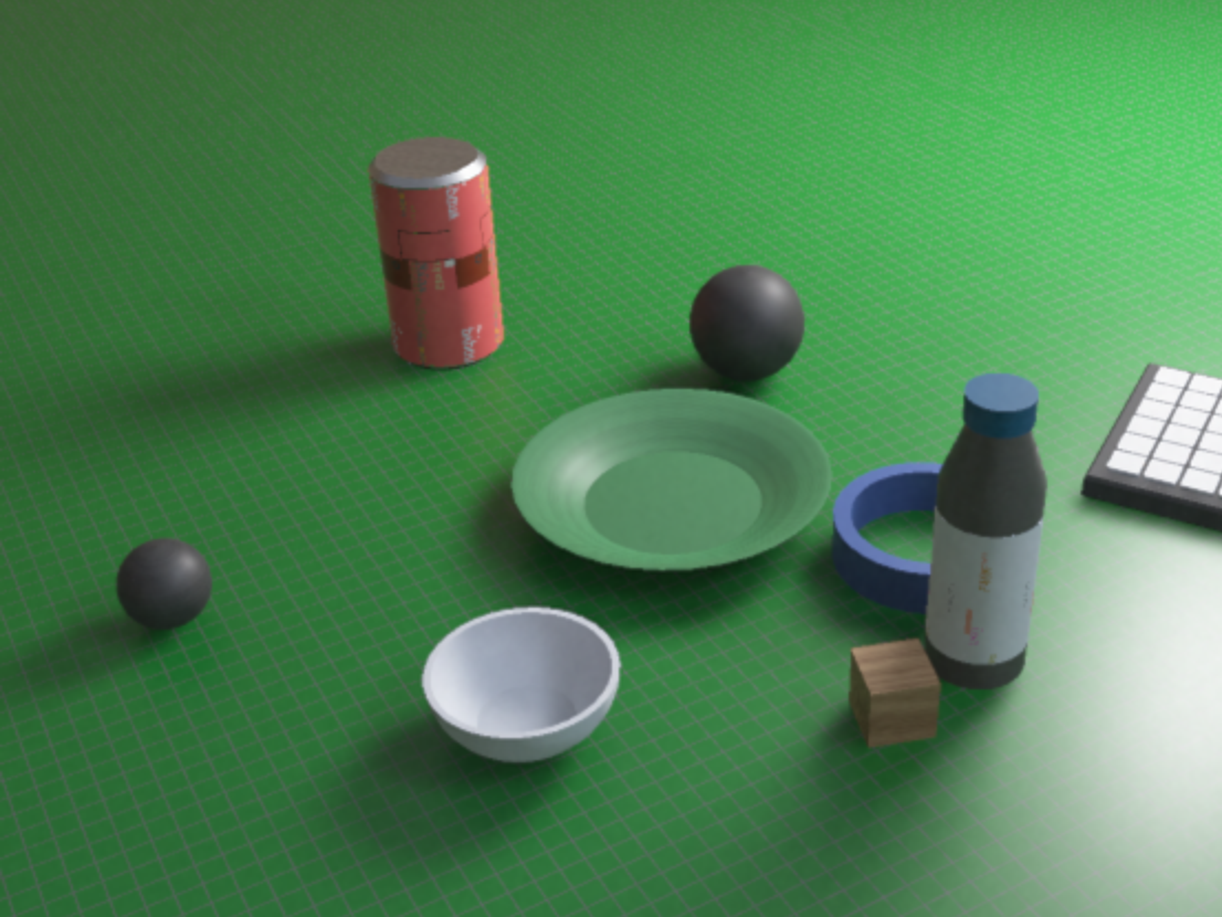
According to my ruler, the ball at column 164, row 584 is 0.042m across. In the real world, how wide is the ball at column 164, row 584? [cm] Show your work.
Real size = 4.2 cm (from the question)
So the width is 4.2 cm.
